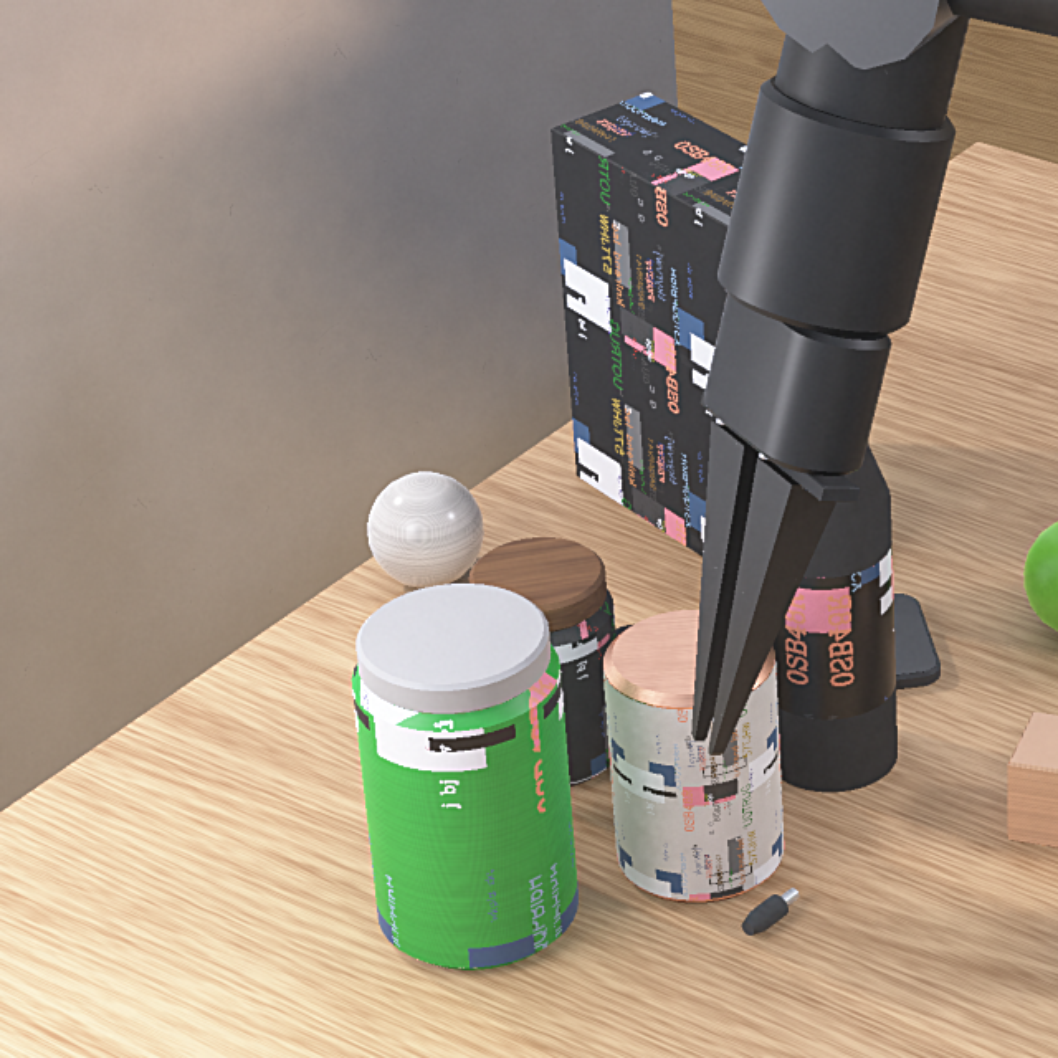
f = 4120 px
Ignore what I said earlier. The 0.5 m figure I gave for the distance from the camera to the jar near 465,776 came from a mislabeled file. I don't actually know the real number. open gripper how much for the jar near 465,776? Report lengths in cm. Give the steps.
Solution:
Distance from the camera ≈ 173.1 cm
Opposite edges: (365, 788), (567, 765)
Span in pixels = √((567 - 365)² + (788 - 765)²) = 203 px
Actual span = distance from the camera × span in pixels / focal length = 173.1 × 203 / 4120 = 8.5 cm
